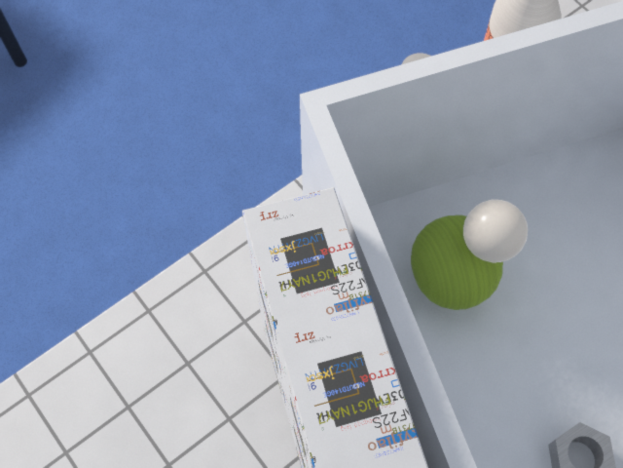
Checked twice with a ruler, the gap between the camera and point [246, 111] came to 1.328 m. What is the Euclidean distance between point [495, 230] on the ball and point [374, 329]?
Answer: 0.122 m
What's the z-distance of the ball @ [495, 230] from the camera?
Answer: 0.421 m
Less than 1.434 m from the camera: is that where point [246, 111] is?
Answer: Yes
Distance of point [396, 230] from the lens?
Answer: 0.513 m
